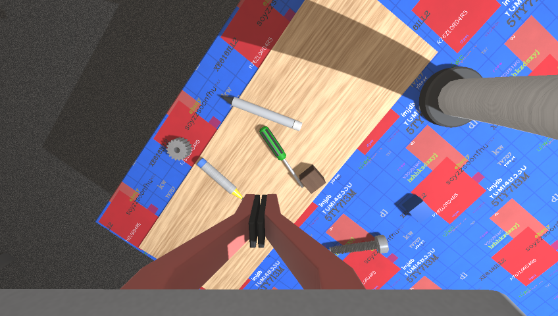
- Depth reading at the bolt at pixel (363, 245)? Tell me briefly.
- Close to 464mm.
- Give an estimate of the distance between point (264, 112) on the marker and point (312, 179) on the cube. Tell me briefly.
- About 131mm apart.
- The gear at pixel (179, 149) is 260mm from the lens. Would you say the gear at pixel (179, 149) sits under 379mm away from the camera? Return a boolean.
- true
